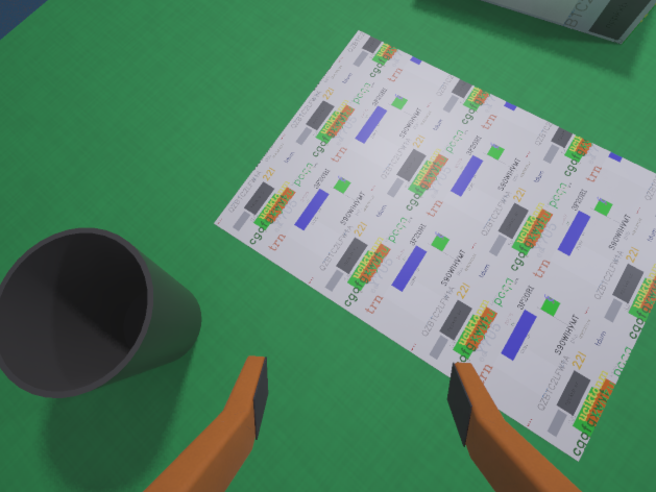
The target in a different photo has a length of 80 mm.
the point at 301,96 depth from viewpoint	337 mm.
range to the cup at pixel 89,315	262 mm.
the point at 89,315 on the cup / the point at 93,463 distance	103 mm.
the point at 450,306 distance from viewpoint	283 mm.
